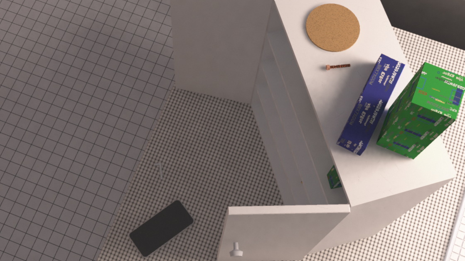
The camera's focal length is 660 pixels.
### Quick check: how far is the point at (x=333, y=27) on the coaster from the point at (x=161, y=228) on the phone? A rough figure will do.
70 centimetres

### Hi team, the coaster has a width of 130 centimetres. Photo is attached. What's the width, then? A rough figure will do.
I think there's been a mix-up: it looks like 10 centimetres, not 130 centimetres.

